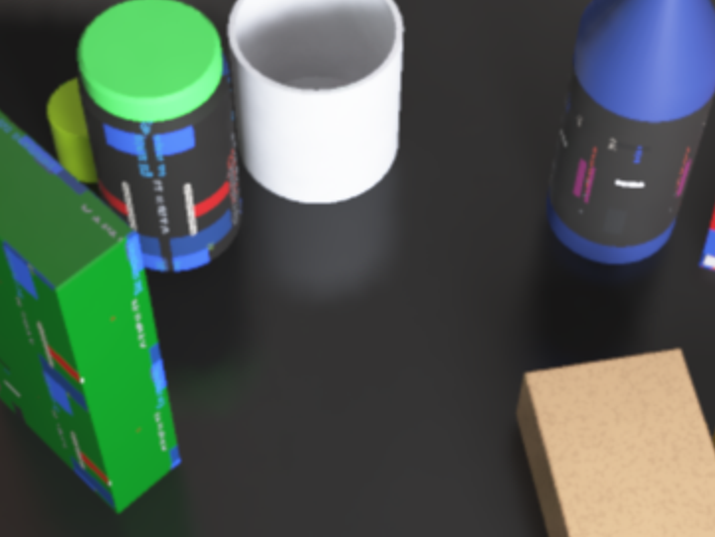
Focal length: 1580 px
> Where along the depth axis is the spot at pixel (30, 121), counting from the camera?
0.866 metres
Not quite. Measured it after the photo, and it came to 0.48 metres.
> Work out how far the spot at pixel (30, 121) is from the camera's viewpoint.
0.48 metres
